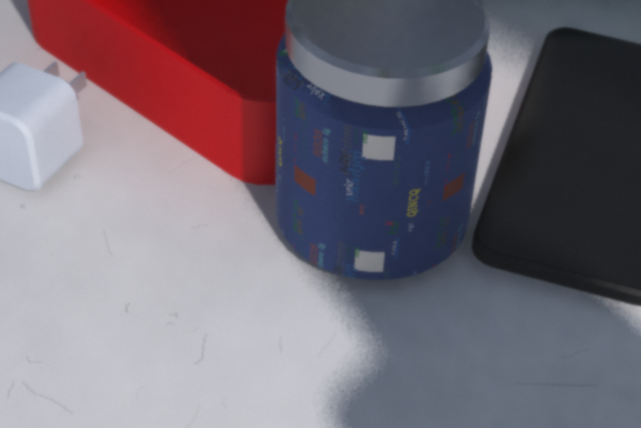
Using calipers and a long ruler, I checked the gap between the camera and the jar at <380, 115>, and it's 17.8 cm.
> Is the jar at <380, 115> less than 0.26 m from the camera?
yep
